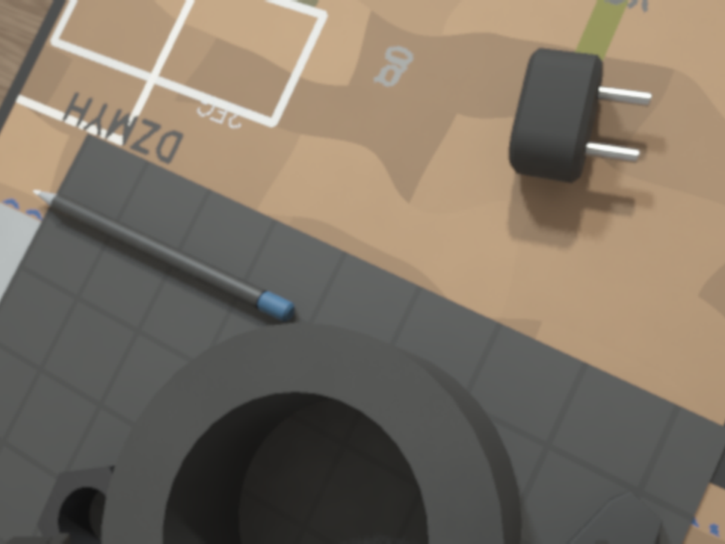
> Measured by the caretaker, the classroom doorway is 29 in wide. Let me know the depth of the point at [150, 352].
around 11 in
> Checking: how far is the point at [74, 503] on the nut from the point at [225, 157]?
around 5 in
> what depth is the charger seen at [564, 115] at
around 9 in
